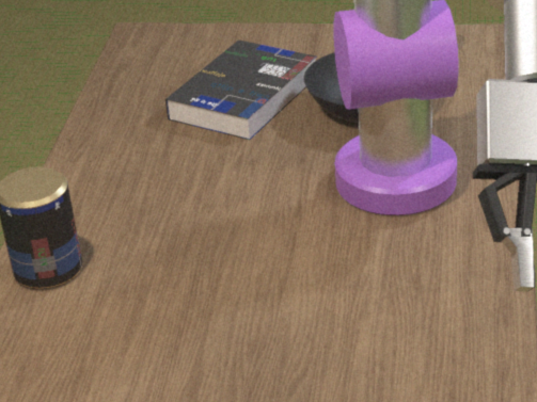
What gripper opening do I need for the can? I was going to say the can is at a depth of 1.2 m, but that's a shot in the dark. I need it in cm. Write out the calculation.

Depth ≈ 130.1 cm
Opposite edges: (4, 235), (74, 220)
Size in the image = √((74 - 4)² + (235 - 220)²) = 72 px
Focal length ≈ 1270 px
True size = depth × size in the image / focal length = 130.1 × 72 / 1270 = 7.4 cm
